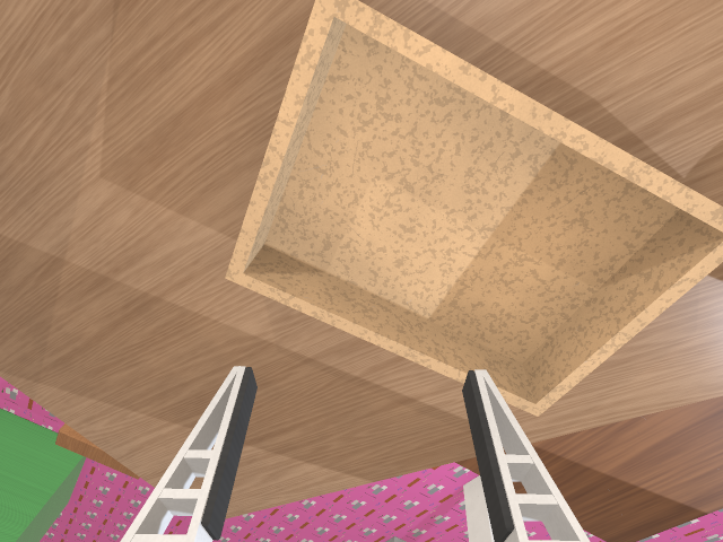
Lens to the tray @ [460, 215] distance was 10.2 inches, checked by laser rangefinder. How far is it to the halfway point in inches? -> 5.1 inches
